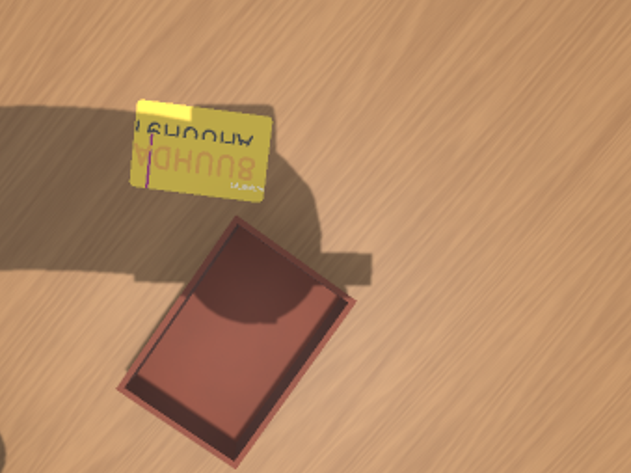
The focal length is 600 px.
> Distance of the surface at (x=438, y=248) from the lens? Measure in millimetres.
402 mm
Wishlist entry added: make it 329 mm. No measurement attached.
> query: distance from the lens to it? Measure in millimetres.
402 mm
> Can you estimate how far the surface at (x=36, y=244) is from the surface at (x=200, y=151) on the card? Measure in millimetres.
122 mm
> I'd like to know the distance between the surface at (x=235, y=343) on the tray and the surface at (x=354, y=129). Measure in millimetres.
158 mm
